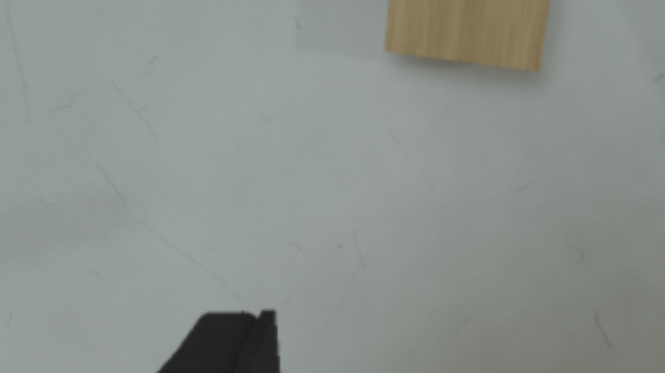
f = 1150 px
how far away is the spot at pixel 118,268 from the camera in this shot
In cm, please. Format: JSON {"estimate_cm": 23}
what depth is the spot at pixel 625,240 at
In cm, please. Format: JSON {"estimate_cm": 21.3}
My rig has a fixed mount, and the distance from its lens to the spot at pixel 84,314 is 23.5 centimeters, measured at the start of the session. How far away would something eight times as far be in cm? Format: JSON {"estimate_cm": 188}
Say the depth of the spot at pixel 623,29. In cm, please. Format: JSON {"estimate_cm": 20.1}
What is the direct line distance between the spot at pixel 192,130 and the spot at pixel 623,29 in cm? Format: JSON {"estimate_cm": 8.2}
